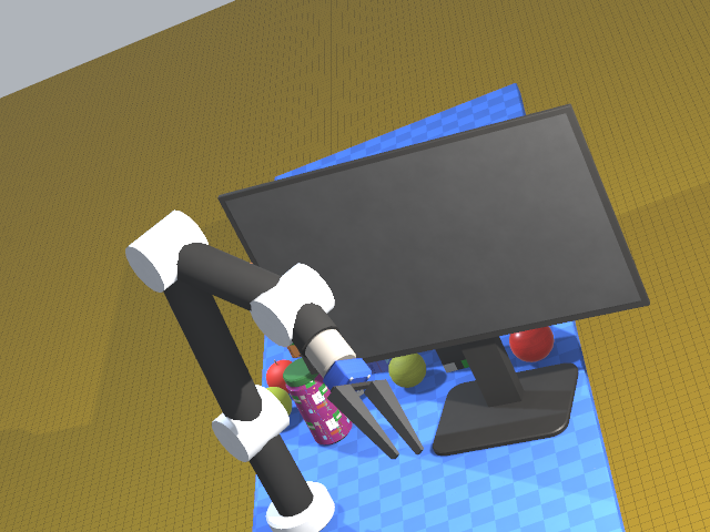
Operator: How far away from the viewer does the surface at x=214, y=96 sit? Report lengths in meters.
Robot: 6.42
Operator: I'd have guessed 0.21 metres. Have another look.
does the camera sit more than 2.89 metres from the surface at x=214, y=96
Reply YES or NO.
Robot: YES
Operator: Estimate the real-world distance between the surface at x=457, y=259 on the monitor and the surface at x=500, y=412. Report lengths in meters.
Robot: 0.28
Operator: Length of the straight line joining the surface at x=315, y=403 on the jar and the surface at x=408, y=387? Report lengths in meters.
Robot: 0.17
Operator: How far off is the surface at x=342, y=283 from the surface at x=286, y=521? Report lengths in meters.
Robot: 0.37
